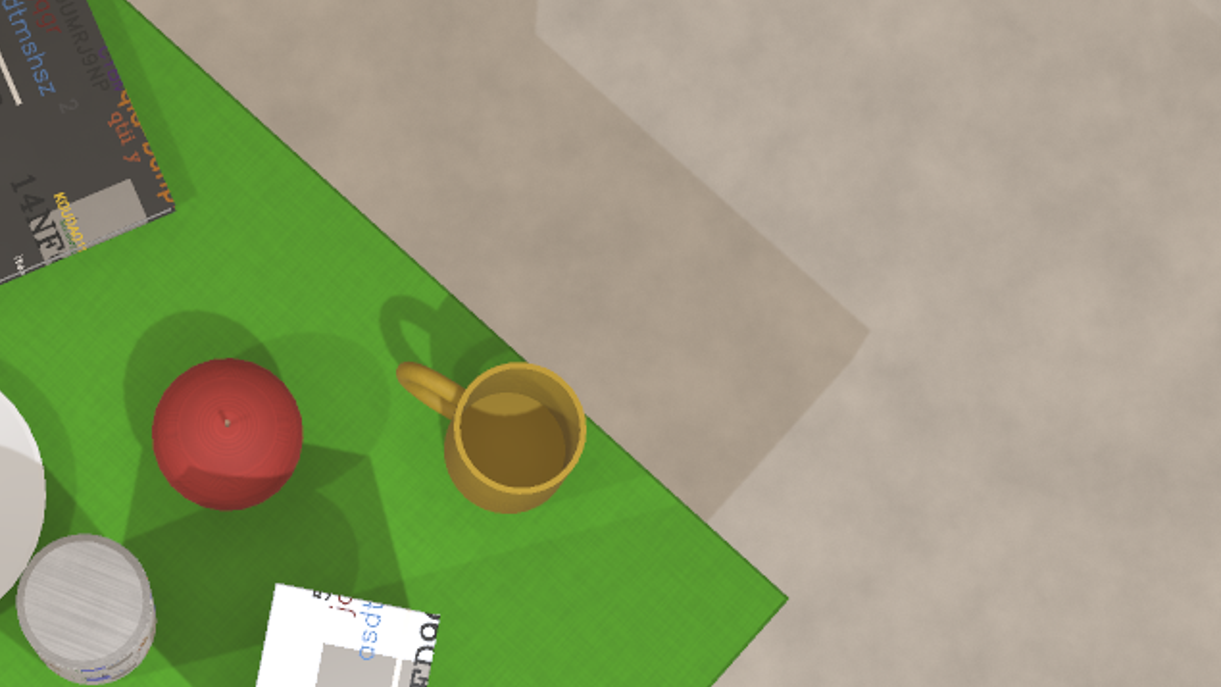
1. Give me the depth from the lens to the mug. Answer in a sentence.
The distance from the camera to the mug is 1.91 metres.
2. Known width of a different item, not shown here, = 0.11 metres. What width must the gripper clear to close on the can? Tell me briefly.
The true width of the can is 0.06 metres.
